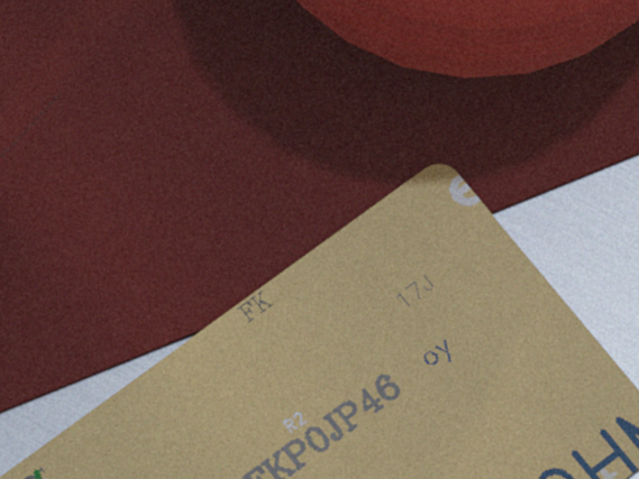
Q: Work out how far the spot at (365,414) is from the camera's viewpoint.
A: 51.7 cm
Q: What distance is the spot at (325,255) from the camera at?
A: 52.5 cm
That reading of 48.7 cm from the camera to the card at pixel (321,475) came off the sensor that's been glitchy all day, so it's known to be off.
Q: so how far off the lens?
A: 51.4 cm
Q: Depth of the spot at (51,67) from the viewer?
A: 53.4 cm
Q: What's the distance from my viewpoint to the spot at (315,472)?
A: 51.4 cm
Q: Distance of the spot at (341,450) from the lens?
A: 51.5 cm
